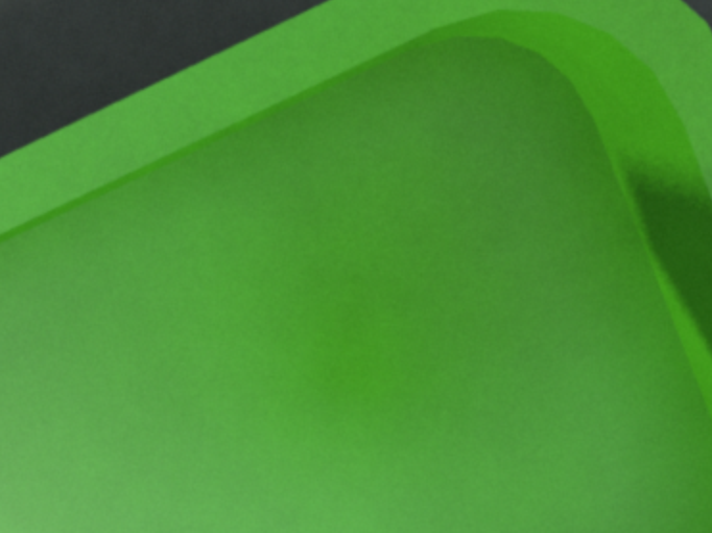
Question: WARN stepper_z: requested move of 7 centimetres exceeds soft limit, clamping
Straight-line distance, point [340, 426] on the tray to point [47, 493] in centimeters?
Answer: 4 centimetres.

